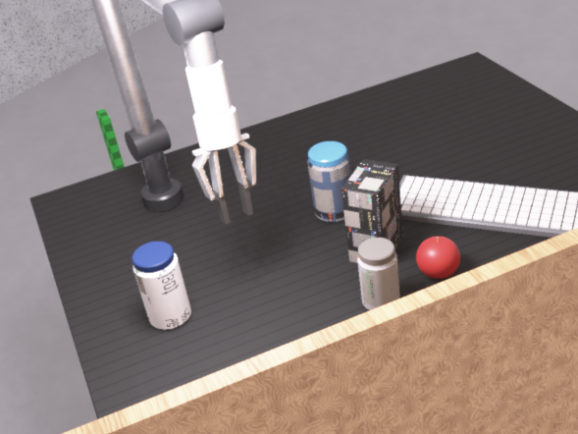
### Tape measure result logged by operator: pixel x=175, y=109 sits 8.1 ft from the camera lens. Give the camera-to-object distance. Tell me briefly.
8.1 ft, as you mentioned.

